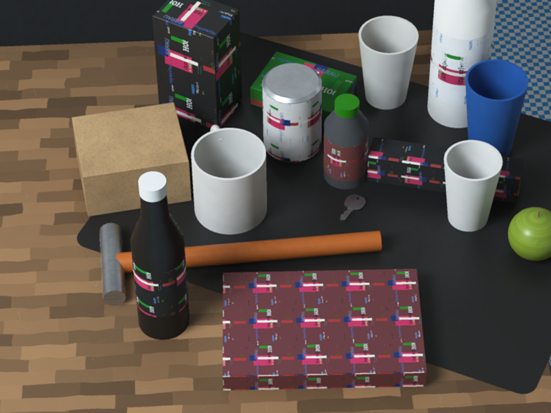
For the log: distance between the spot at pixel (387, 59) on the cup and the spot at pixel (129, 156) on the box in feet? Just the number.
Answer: 1.2
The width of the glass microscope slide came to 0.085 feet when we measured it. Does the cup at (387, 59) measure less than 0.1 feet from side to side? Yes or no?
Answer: no
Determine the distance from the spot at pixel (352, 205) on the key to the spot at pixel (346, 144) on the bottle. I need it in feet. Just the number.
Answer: 0.3
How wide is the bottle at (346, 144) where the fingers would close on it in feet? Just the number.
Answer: 0.2
